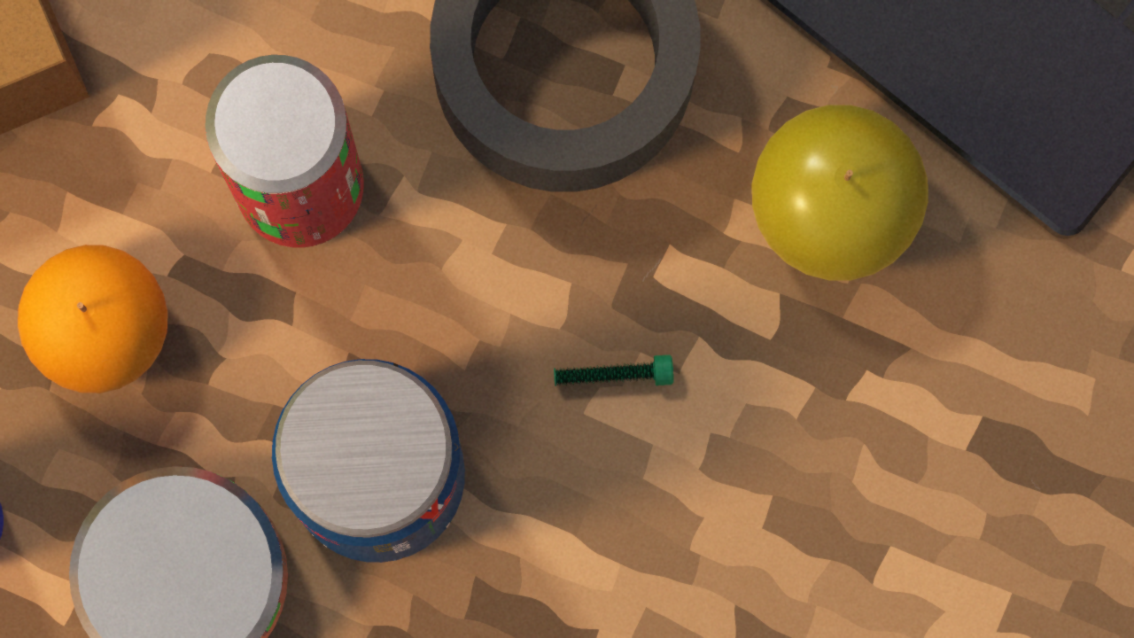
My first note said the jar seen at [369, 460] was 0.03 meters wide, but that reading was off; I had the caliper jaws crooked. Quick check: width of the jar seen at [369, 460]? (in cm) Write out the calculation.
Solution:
Depth ≈ 124.3 cm
Edges: (280, 490), (457, 431)
Size in the image = √((457 - 280)² + (490 - 431)²) = 187 px
Focal length ≈ 3290 px
True size = depth · size in the image / focal length = 124.3 · 187 / 3290 = 7.1 cm
